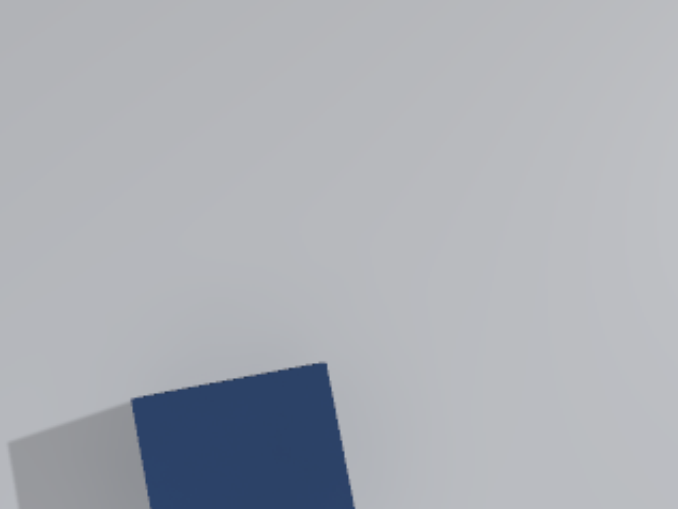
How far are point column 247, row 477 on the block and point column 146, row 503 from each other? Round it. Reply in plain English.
Roughly 6 centimeters.
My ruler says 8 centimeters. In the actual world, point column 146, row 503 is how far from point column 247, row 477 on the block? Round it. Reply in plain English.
Straight line: 8 centimeters.
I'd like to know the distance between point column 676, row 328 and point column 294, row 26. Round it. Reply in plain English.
Straight line: 19 centimeters.
